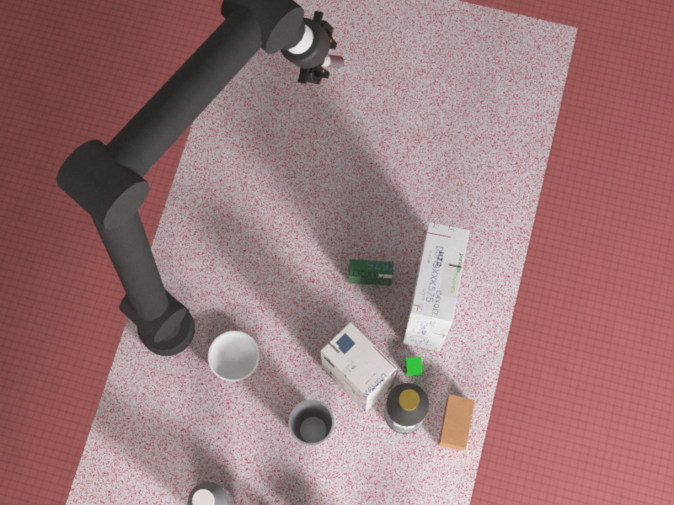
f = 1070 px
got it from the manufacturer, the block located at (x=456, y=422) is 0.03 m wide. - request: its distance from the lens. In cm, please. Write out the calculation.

Actual size = 3.0 cm (from the question)
Opposite edges: (442, 420), (470, 425)
Apparent size = sqrt((470 - 442)**2 + (425 - 420)**2) = 28 px
Depth = focal length * actual size / apparent size = 1070 * 3.0 / 28 = 114.6 cm
